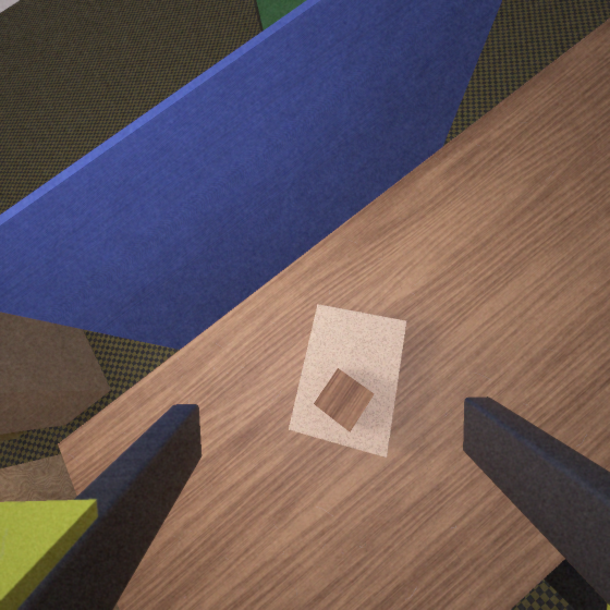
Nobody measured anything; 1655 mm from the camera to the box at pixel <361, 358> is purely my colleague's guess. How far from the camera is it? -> 355 mm, roughly.
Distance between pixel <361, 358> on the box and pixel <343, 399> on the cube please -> Just about 71 mm.
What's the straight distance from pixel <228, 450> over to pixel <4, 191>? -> Around 2641 mm.
